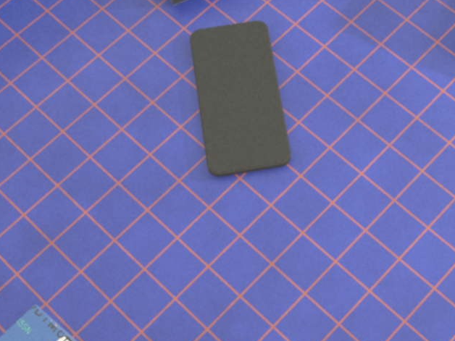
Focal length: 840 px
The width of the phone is 7.3 cm.
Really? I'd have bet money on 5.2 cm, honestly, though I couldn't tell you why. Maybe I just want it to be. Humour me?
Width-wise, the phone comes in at 7.3 cm.
